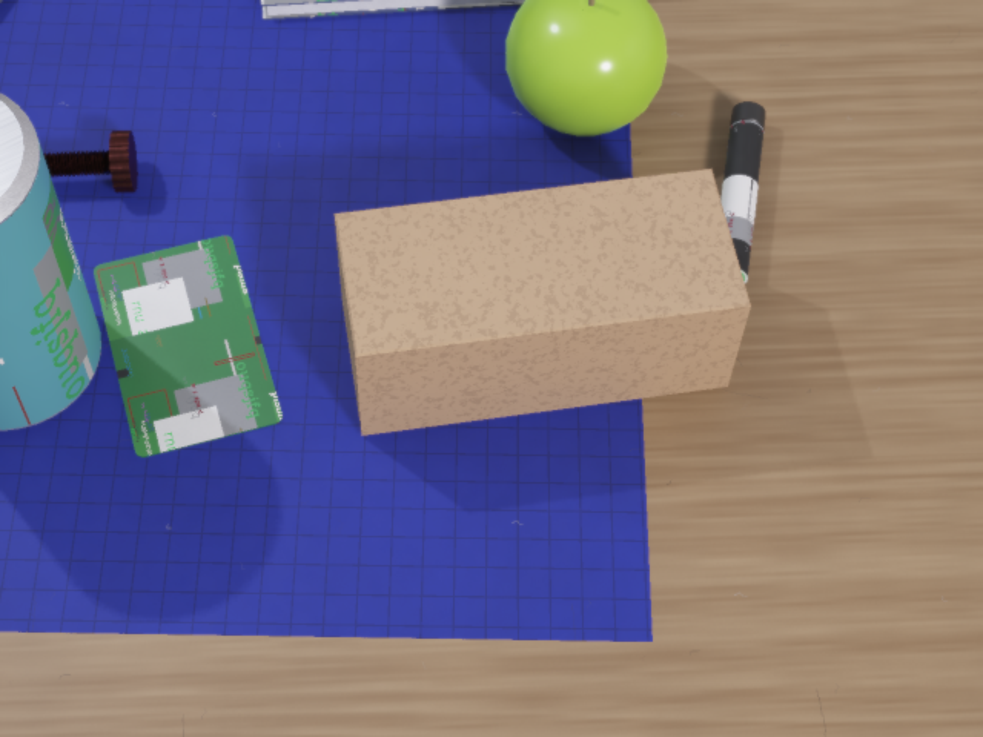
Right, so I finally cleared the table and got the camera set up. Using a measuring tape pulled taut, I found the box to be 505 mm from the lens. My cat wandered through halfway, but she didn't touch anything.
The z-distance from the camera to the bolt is 571 mm.
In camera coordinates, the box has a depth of 505 mm.
